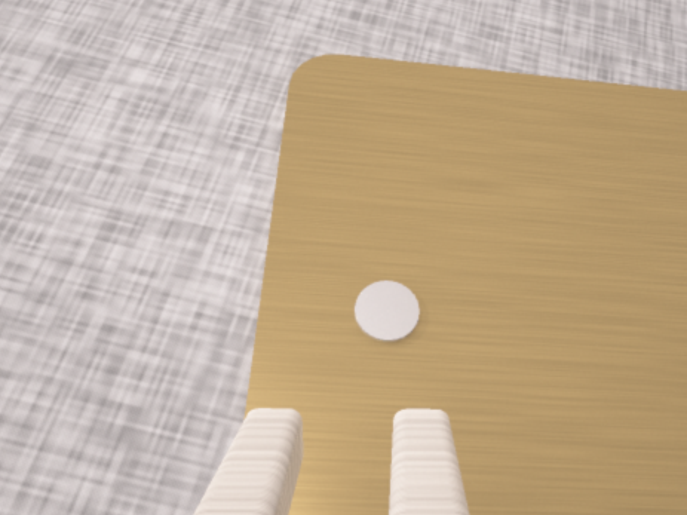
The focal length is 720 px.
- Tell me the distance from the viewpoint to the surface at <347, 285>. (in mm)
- 211 millimetres.
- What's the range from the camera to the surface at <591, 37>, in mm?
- 265 millimetres.
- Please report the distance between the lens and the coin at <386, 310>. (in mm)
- 205 millimetres.
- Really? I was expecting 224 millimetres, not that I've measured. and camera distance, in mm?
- 205 millimetres.
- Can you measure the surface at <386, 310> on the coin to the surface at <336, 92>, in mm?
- 82 millimetres.
